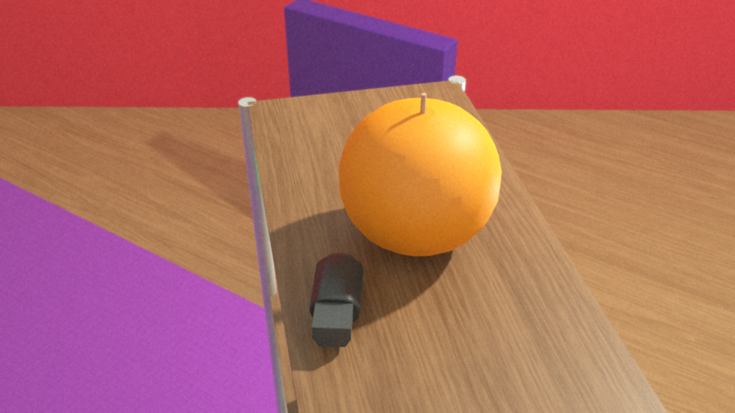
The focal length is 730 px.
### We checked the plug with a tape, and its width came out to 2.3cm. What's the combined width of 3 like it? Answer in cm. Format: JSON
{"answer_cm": 6.9}

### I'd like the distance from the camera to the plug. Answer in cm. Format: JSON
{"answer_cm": 33.8}

